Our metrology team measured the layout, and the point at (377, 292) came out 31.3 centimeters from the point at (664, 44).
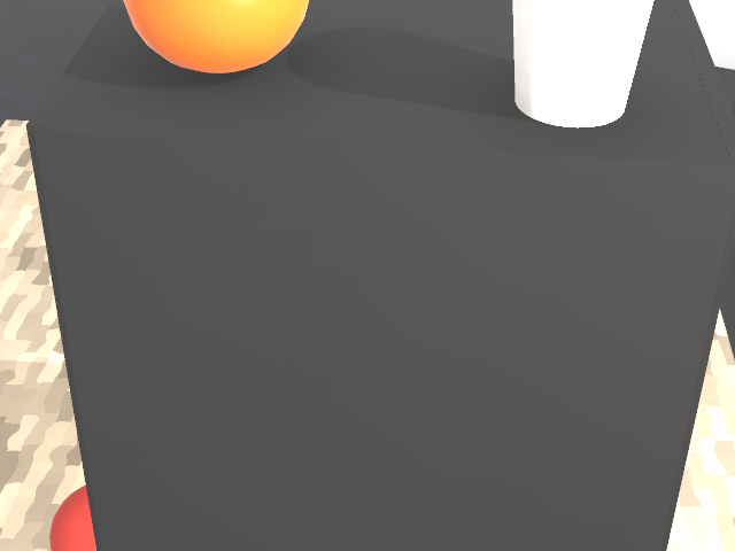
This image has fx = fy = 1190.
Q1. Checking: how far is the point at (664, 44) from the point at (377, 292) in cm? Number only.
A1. 31.3

